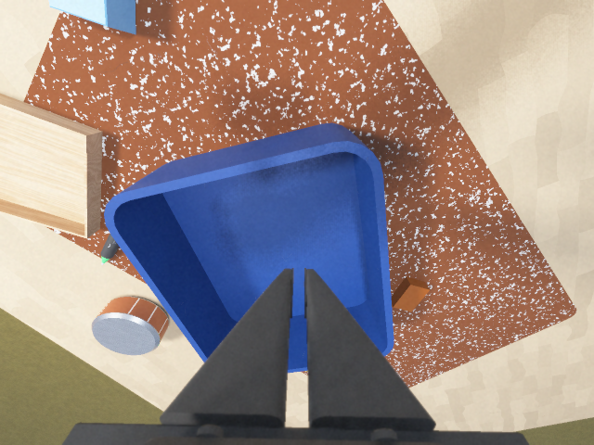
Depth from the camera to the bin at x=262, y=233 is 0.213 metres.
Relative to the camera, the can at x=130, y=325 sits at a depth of 0.237 metres.
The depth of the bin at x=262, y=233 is 0.213 metres.
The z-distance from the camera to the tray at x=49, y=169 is 0.184 metres.
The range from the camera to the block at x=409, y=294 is 0.238 metres.
